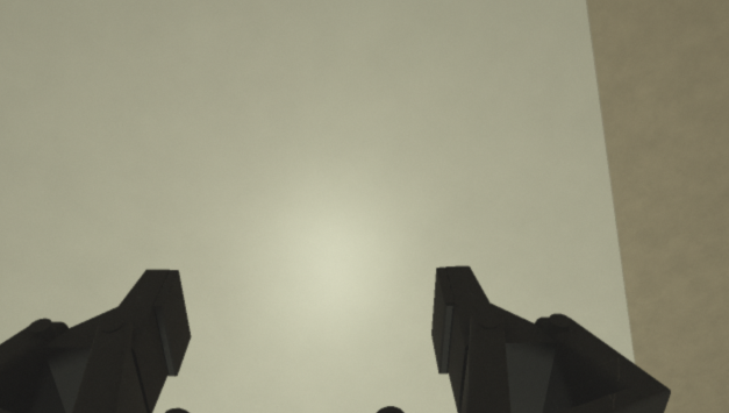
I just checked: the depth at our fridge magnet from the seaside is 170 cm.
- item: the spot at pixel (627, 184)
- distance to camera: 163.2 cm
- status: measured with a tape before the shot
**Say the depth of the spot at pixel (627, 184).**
163.2 cm

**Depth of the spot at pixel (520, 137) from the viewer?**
58.7 cm

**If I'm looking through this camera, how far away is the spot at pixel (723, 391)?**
198.7 cm

